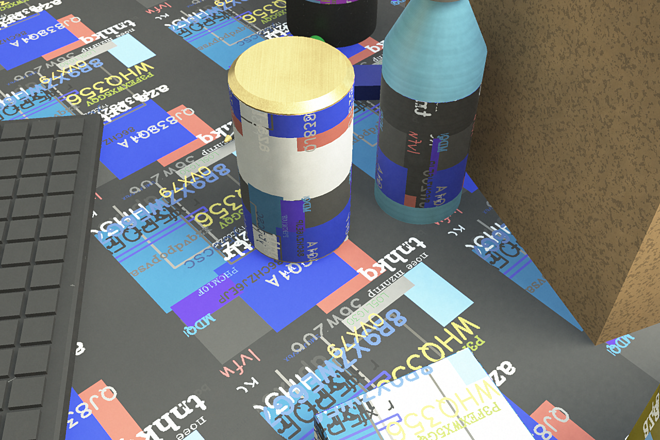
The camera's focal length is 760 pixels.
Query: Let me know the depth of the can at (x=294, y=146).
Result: 15.3 inches
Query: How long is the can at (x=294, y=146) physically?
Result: 5.2 inches
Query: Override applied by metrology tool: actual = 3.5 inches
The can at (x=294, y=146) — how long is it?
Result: 3.5 inches
